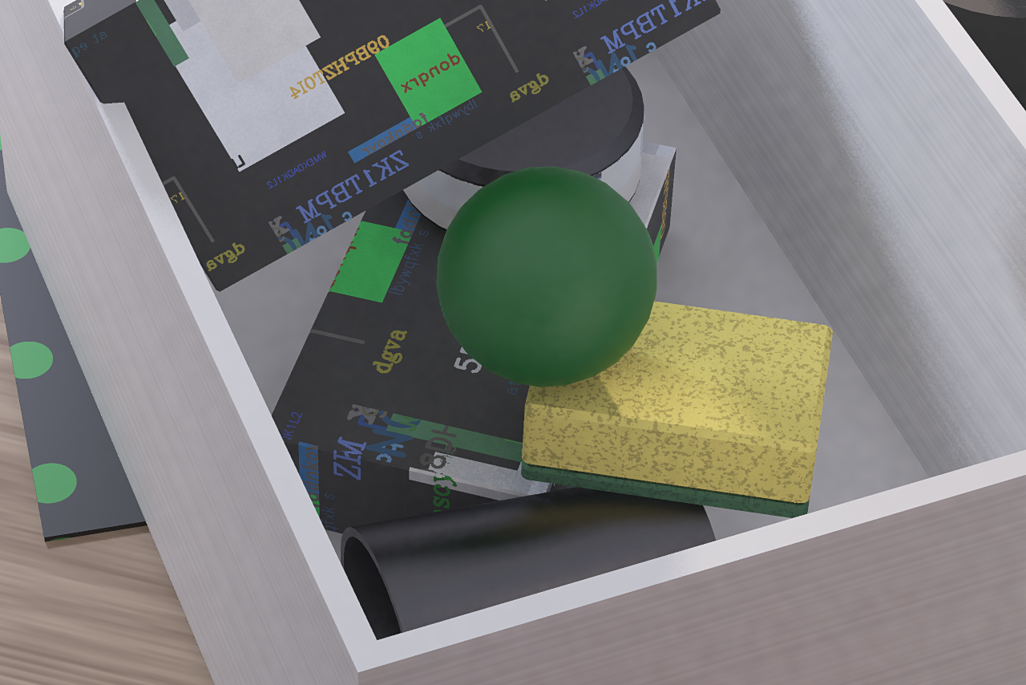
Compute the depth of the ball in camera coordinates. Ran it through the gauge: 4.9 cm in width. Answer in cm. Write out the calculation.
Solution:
True span ~ 4.9 cm (as stated)
Edge pixels: (437, 276), (656, 276)
Span in pixels = 656 - 437 = 219 px
Focal length ~ 3240 px
Depth = focal length * true span / span in pixels = 3240 * 4.9 / 219 = 72.5 cm
